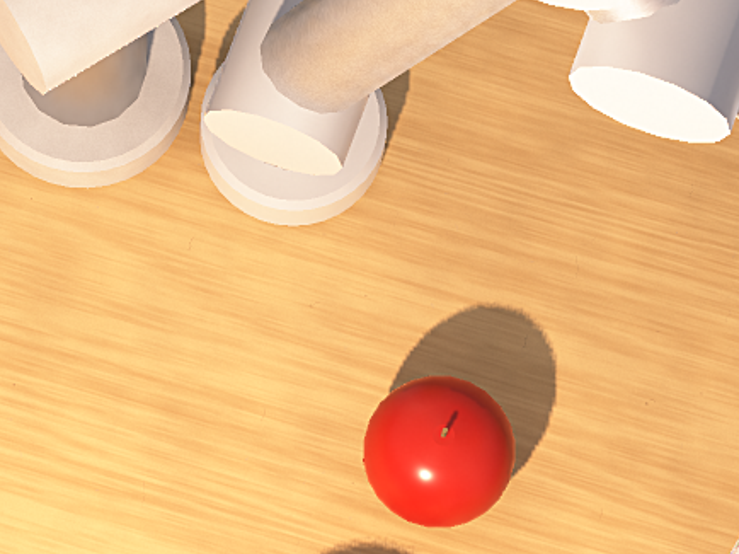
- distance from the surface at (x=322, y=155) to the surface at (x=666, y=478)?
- approximately 0.25 m
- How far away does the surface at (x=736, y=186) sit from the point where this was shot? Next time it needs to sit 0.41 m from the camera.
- approximately 2.38 m
